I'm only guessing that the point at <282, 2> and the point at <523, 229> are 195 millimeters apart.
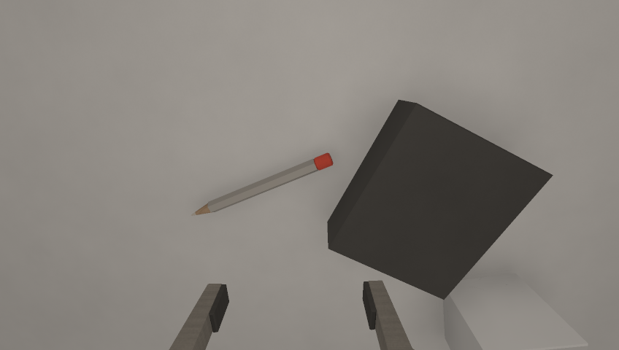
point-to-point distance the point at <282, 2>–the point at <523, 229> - 241 millimeters
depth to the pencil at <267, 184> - 188 millimeters
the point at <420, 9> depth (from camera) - 155 millimeters
